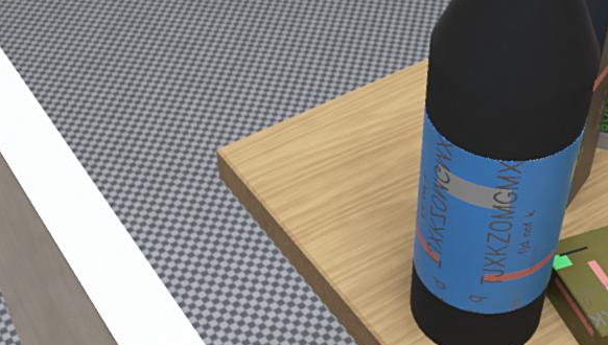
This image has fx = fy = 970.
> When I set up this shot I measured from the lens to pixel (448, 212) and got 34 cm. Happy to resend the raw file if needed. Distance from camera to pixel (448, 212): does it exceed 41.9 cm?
No.
